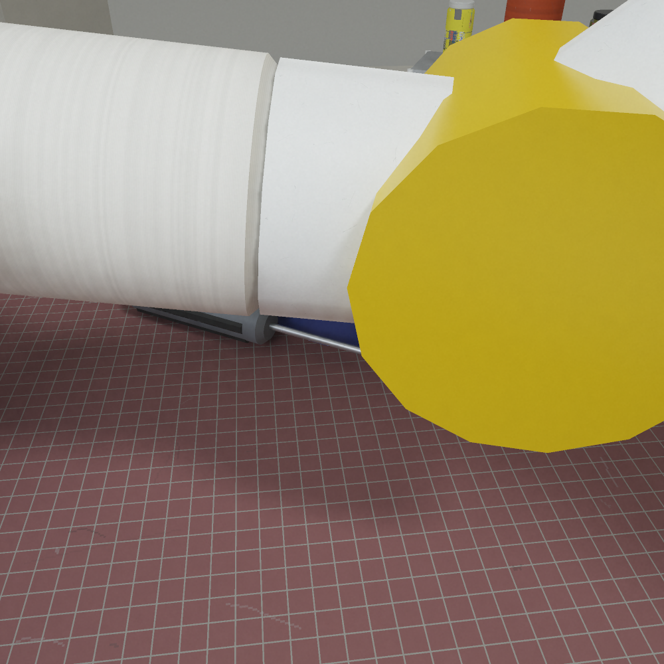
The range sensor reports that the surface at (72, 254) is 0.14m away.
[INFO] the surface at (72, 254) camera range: 0.14m
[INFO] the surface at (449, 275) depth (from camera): 0.132m
